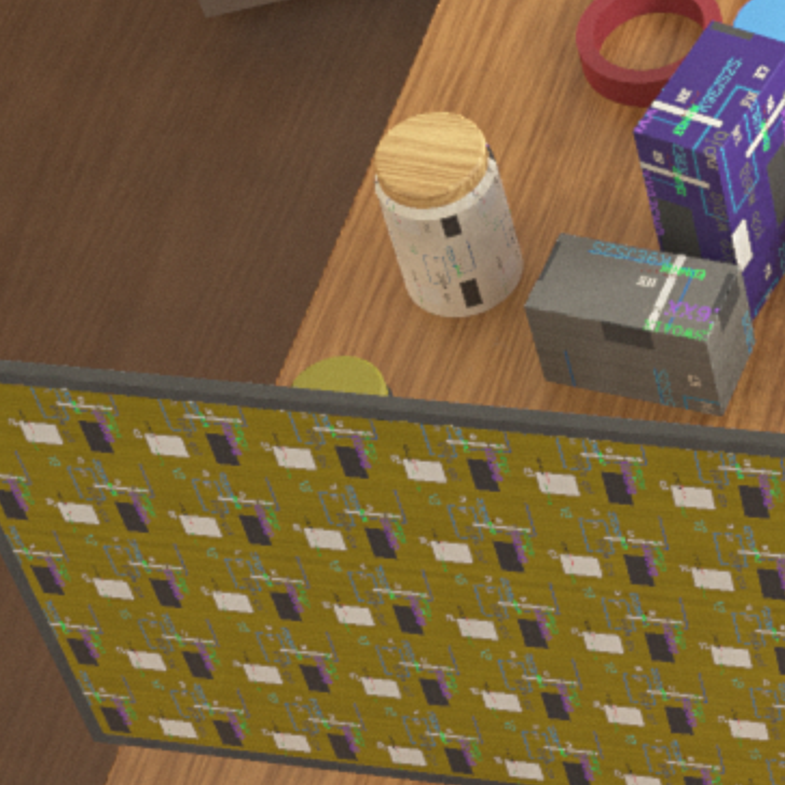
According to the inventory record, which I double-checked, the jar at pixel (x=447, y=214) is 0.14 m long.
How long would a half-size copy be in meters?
0.07 m
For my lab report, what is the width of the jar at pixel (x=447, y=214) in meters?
0.08 m
